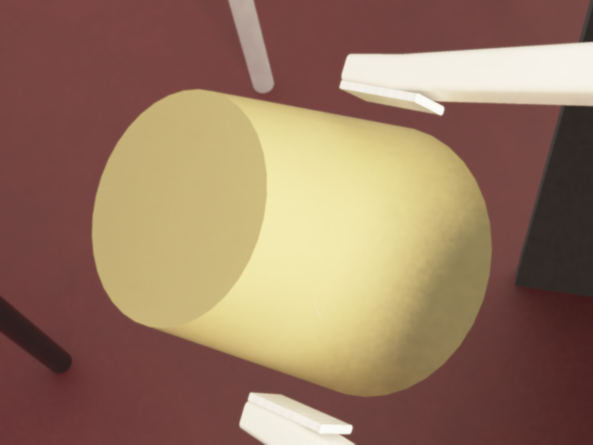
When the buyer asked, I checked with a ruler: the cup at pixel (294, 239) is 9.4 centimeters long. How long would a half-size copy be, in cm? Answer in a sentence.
Going by the figure you gave, it's 4.7cm.

